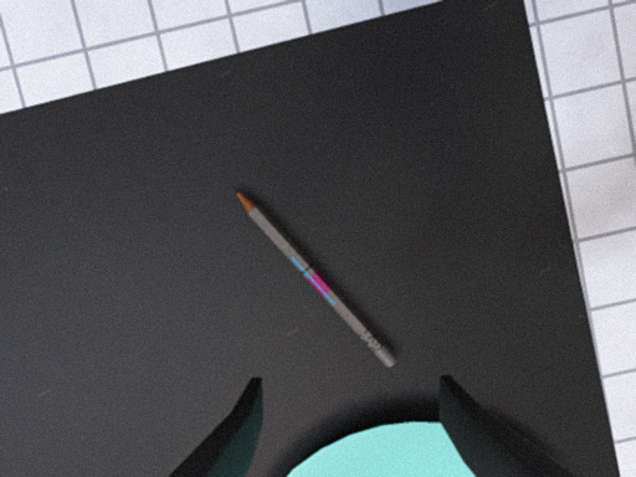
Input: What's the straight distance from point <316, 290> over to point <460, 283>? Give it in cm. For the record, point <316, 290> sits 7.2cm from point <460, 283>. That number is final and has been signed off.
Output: 7.2cm.
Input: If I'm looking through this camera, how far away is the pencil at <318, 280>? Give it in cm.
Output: 15.1cm.
